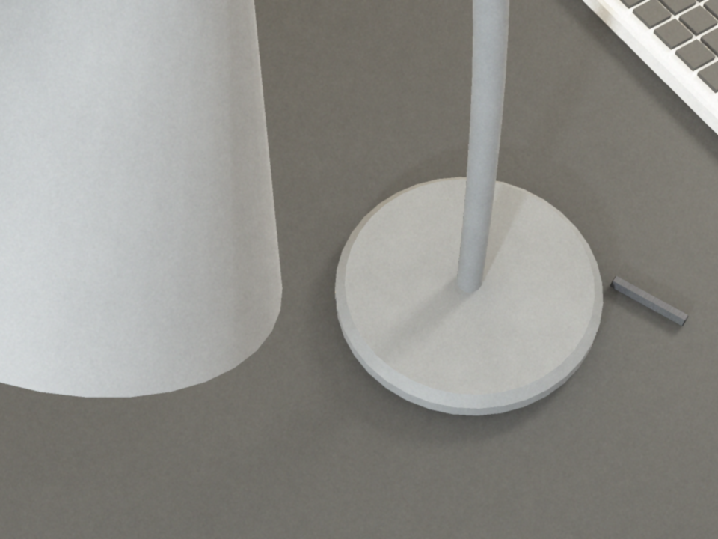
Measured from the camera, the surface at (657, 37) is 0.699 metres away.
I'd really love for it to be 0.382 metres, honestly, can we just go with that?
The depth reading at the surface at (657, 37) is 0.699 metres.
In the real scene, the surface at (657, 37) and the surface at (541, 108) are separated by 0.081 metres, point to point.
